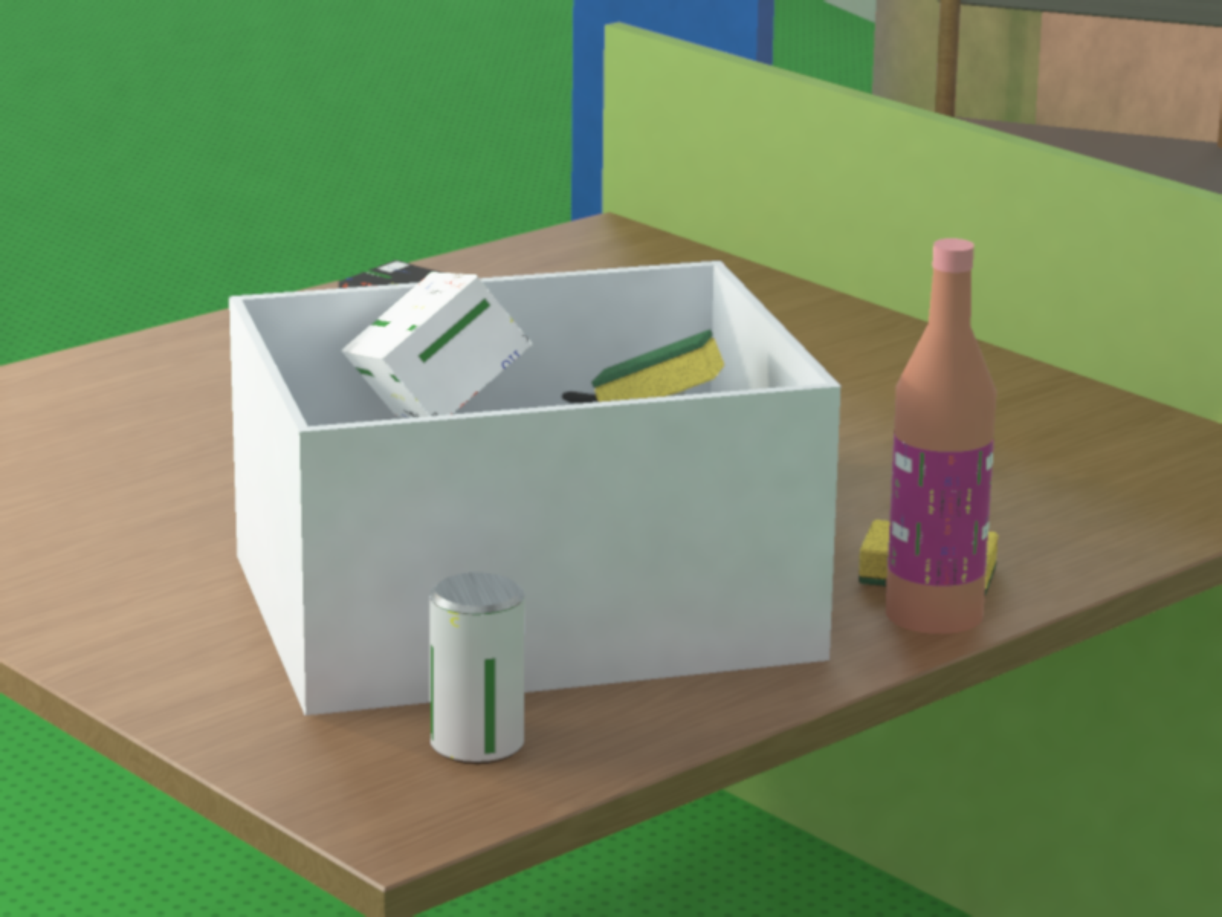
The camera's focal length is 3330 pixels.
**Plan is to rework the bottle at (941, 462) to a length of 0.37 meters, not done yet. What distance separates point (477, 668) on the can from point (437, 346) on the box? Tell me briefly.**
Going straight from point (477, 668) on the can to point (437, 346) on the box covers 0.28 meters.

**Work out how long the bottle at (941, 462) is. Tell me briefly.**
The overall length of the bottle at (941, 462) works out to 0.31 meters.

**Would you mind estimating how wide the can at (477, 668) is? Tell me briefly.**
The width across the can at (477, 668) works out to 0.06 meters.

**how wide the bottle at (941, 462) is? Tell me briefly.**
The width of the bottle at (941, 462) is 0.07 meters.

